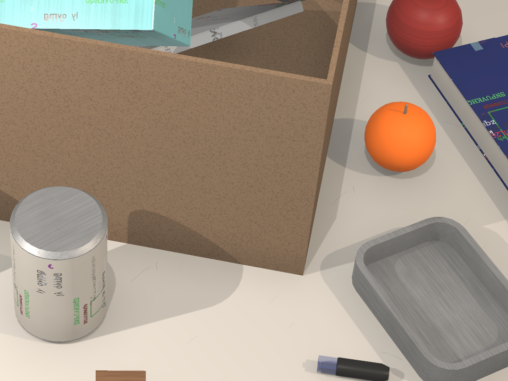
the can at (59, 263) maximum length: 5 inches
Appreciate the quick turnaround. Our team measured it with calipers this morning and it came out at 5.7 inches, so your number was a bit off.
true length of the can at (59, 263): 5.7 inches
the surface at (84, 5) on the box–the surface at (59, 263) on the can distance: 8.7 inches
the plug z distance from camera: 55.8 inches
